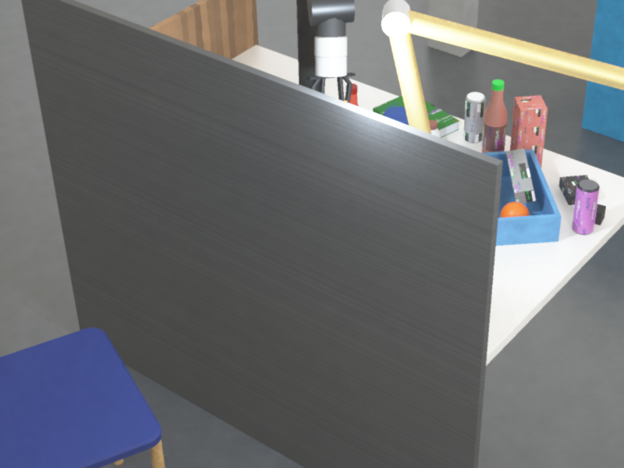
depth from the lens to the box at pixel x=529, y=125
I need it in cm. 317 cm.
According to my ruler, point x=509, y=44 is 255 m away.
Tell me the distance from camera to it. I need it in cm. It looks closer to 255 cm, so I'd double-check that 255 m.
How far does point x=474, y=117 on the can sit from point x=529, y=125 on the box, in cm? 19 cm.
